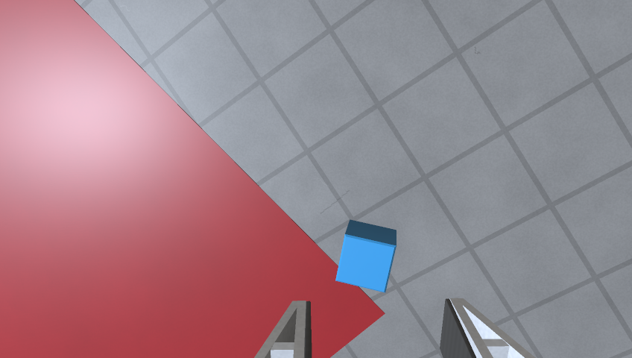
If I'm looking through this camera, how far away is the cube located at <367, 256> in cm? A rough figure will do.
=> approx. 18 cm
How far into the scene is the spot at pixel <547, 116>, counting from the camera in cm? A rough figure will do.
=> approx. 18 cm
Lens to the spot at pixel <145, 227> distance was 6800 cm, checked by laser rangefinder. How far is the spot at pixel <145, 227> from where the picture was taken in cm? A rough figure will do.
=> About 22 cm, going by the photo. Is 6800 cm a typo?
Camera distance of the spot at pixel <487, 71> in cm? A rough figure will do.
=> approx. 18 cm
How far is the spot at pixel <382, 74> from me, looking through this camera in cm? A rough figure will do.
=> approx. 19 cm
